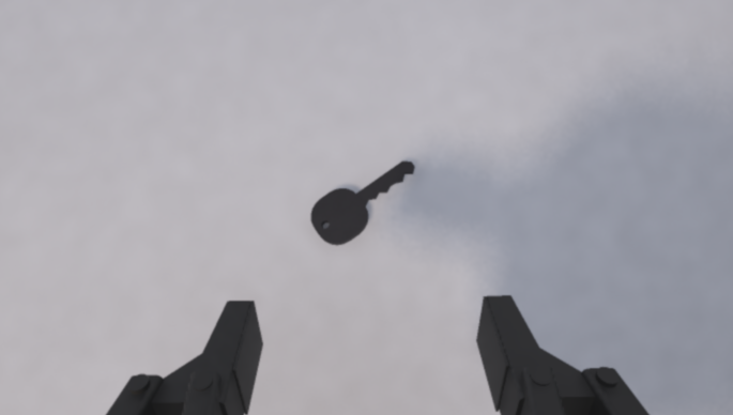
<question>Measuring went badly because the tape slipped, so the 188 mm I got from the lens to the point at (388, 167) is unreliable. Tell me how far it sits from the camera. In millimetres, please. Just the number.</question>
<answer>225</answer>
